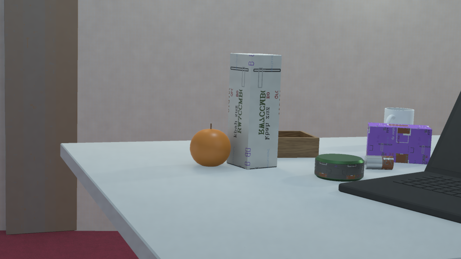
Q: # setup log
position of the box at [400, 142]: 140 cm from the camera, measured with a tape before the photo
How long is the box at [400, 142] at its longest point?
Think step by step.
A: Distance ≈ 140.0 cm (from the question)
Endpoints: (367, 141), (430, 145)
Size in pixels = √((430 − 367)² + (145 − 141)²) = 63 px
Focal length ≈ 710 px
Real size = distance × size in pixels / focal length = 140.0 × 63 / 710 = 12.4 cm
